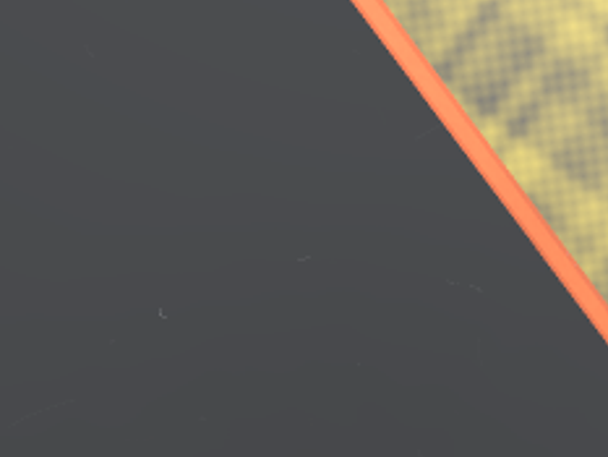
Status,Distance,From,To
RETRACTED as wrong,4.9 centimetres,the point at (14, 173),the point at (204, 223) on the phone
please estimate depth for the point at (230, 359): 15.5 centimetres
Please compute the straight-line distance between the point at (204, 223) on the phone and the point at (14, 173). 2.3 centimetres
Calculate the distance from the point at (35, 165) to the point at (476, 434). 6.2 centimetres
